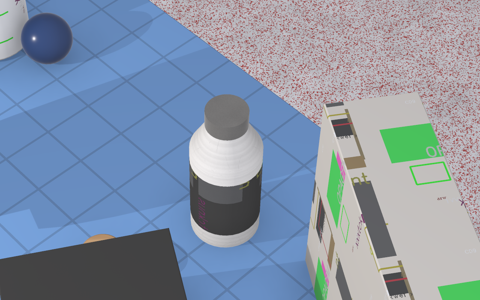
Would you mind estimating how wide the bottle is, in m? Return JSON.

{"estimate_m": 0.05}

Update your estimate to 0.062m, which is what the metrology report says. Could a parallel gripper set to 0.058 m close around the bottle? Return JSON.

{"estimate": false}

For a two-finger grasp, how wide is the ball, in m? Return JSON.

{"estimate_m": 0.052}

